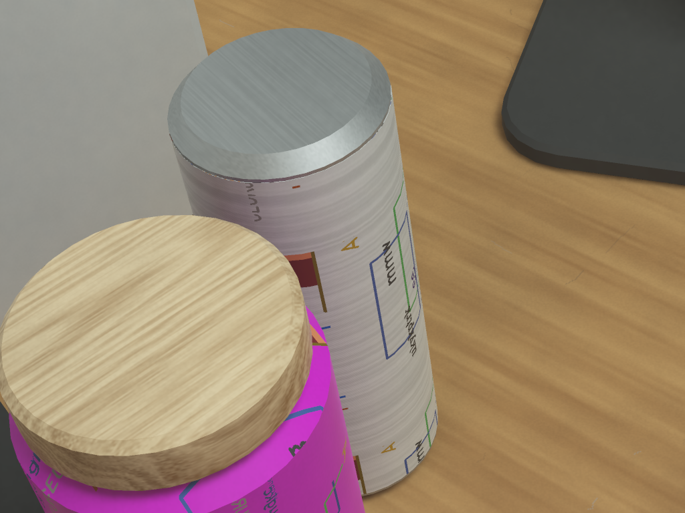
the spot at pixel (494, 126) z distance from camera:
51.3 cm
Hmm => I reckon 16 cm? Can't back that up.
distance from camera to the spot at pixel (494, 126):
51.3 cm
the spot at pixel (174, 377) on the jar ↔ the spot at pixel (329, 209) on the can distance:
7.7 cm
